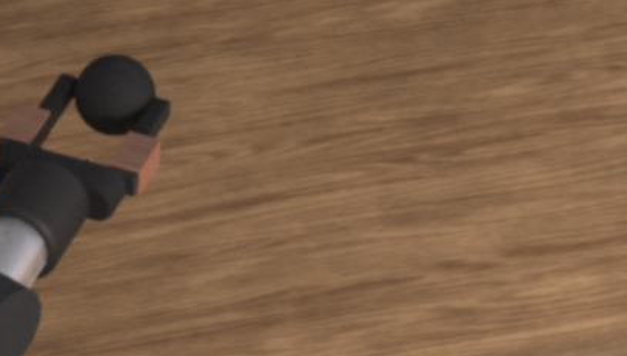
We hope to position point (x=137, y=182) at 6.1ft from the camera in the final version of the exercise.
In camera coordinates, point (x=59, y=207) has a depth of 7.1ft.
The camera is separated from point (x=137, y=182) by 7.3ft.
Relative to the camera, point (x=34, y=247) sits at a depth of 7ft.
